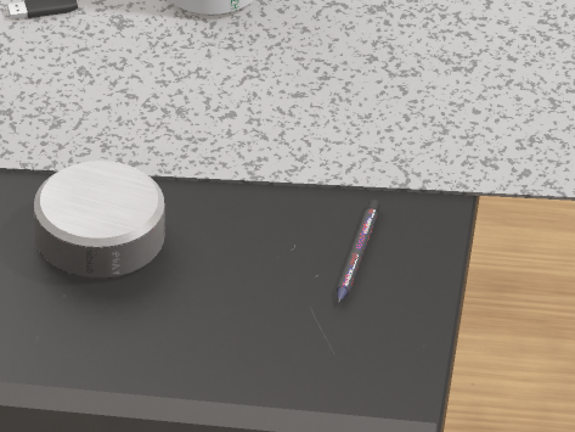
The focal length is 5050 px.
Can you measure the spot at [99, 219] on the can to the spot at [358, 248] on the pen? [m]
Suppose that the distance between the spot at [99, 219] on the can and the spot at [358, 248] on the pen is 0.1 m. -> 0.1
